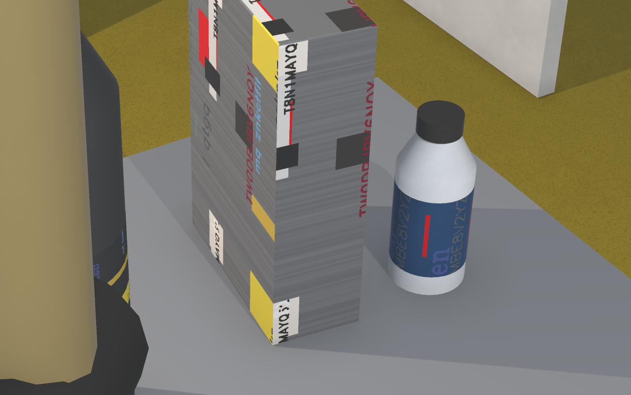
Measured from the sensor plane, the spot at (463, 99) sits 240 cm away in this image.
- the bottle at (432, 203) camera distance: 97 cm.
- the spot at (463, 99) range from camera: 240 cm.
